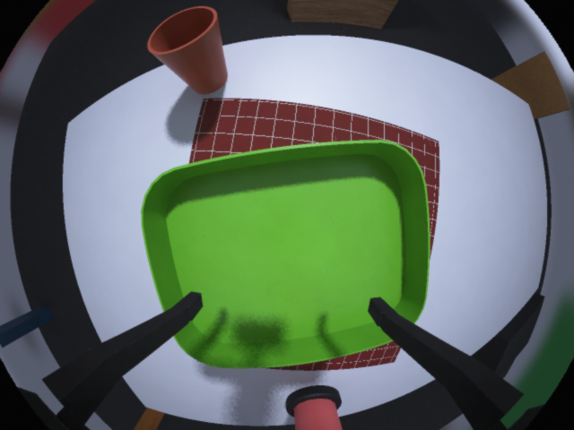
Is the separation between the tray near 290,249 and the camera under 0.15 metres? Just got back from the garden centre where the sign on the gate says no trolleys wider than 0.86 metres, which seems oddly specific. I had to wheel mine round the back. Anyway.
no
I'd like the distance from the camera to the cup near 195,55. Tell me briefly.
Roughly 0.12 metres from the viewpoint.
